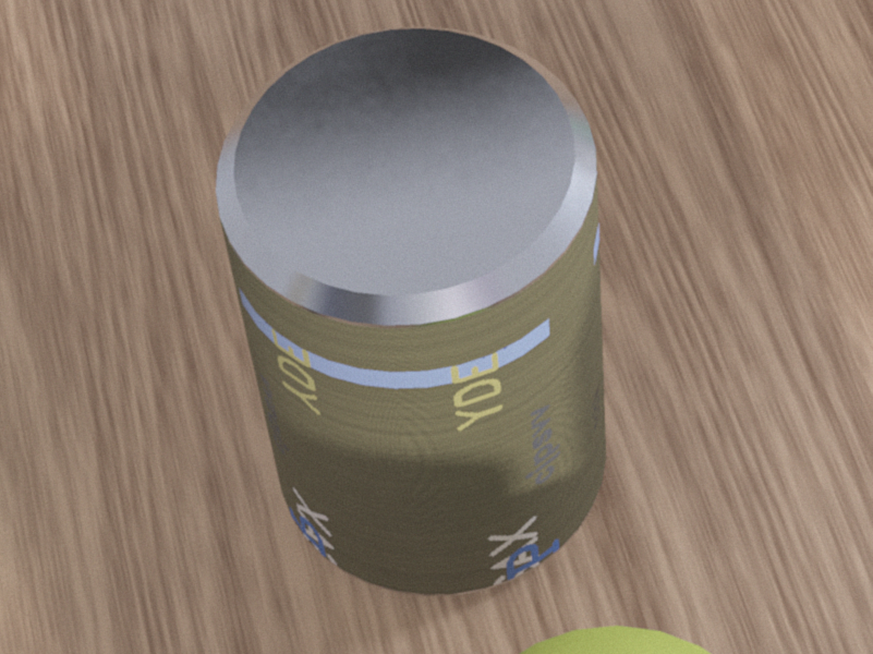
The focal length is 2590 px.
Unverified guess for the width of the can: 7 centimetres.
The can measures 7.2 centimetres across.
